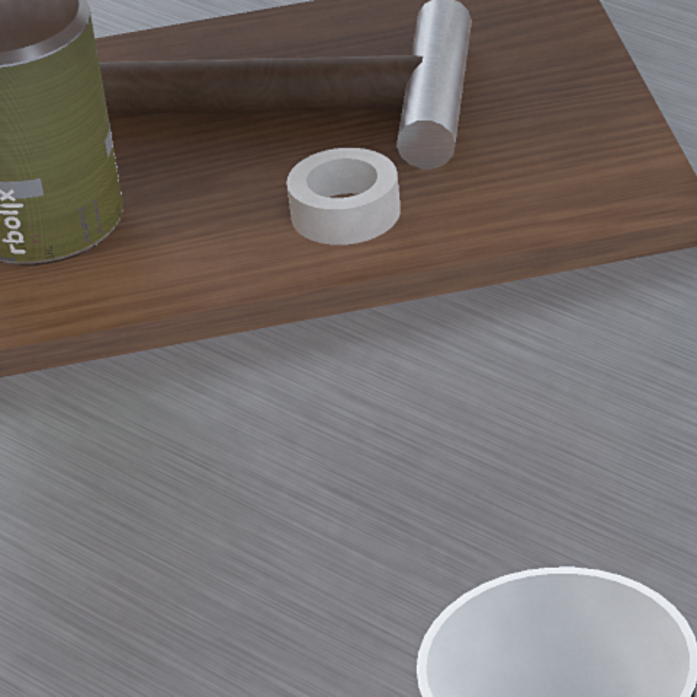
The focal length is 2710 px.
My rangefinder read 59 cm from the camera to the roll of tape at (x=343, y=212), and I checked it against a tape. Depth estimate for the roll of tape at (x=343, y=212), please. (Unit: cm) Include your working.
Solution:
Depth = 59.0 cm (from the question)
No estimate is needed, so the answer is 59.0 cm.
